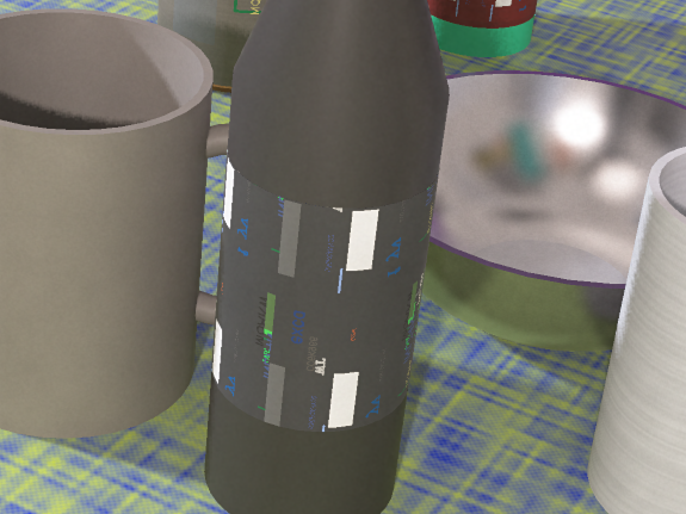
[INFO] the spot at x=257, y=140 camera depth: 47.8 cm
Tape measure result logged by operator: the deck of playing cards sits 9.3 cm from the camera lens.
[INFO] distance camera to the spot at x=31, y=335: 54.7 cm
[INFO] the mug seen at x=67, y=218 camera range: 52.5 cm
